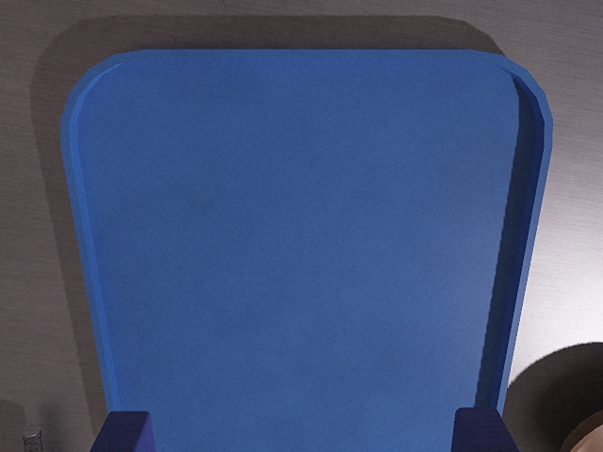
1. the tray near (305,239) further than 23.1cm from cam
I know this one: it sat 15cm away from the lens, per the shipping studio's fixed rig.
no
